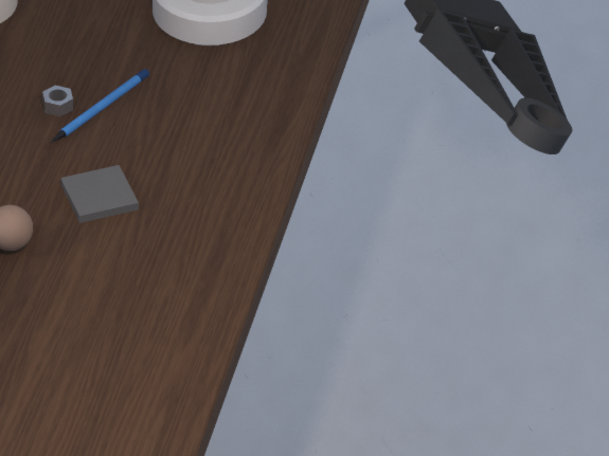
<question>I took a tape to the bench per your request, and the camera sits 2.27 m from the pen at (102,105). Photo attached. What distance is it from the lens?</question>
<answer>2.27 m</answer>
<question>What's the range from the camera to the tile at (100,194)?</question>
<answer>2.19 m</answer>
